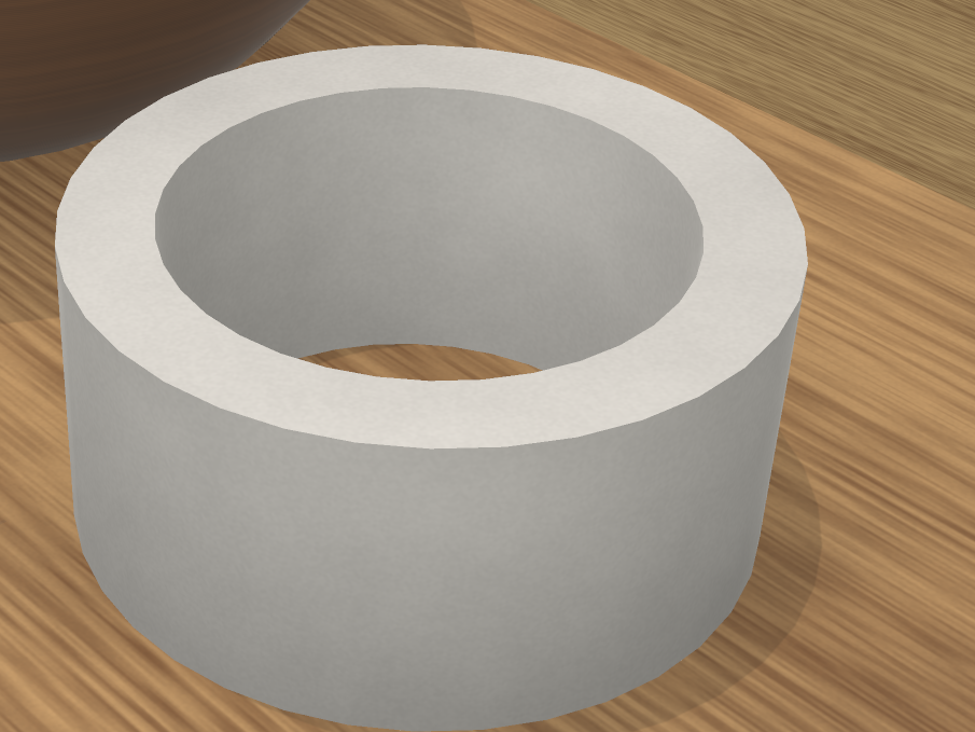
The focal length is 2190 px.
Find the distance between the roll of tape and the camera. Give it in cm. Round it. 27 cm.
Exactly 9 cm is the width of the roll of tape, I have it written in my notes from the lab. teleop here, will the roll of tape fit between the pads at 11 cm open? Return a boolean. True
